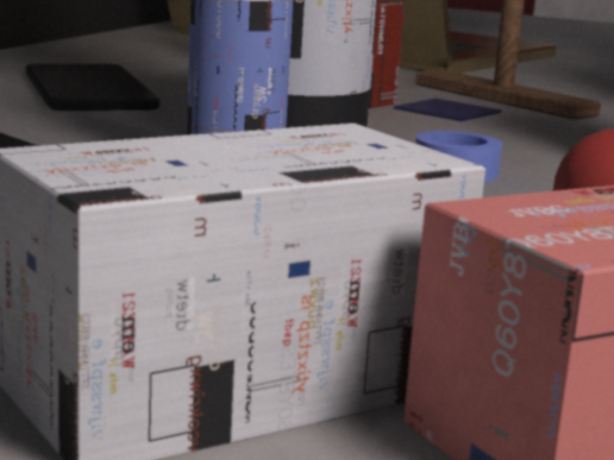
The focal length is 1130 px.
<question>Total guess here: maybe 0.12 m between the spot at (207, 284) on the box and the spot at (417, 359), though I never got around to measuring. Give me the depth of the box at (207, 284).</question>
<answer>roughly 0.296 m</answer>
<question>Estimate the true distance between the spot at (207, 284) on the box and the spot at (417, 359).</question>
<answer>roughly 0.068 m</answer>
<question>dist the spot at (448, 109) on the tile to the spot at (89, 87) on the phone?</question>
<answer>roughly 0.259 m</answer>
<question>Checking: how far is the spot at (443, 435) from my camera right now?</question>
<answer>roughly 0.317 m</answer>
